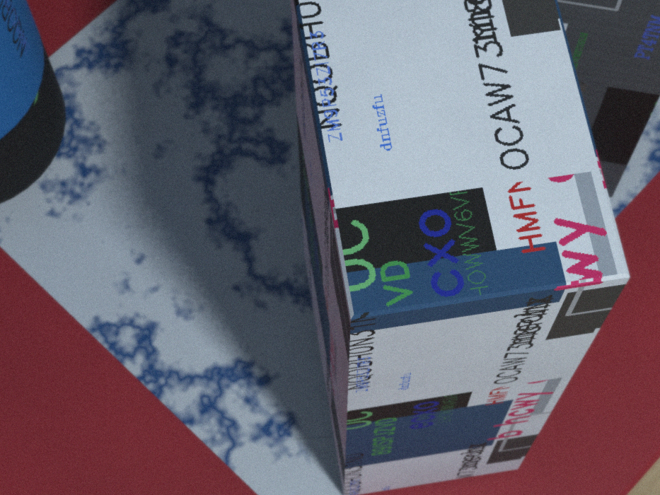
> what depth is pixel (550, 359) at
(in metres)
0.335
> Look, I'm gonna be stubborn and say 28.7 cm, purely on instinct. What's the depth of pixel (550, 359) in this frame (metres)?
0.335
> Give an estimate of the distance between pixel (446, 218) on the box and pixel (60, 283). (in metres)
0.233
